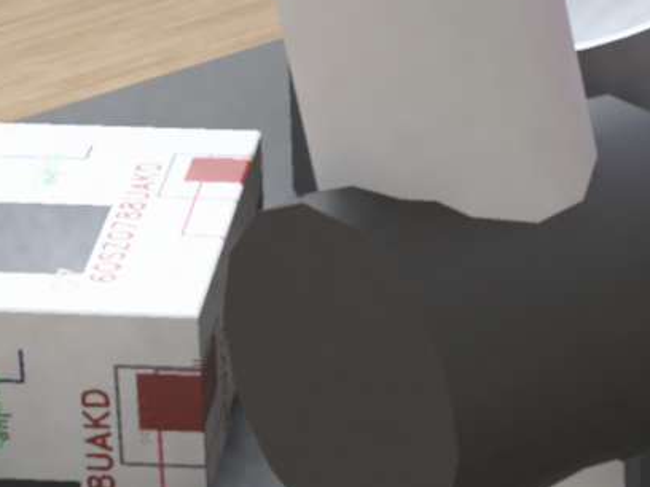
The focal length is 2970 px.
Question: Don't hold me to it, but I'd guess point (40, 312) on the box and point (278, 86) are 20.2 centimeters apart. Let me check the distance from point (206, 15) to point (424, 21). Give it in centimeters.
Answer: 284.1

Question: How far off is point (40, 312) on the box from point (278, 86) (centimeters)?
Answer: 27.9

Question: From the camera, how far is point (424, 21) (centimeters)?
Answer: 53.9

